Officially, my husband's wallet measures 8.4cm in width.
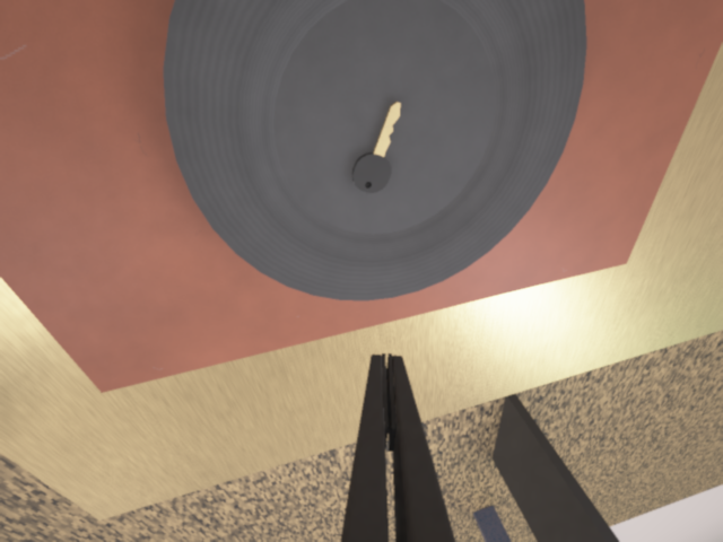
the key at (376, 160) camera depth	19.7cm
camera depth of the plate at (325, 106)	17.9cm
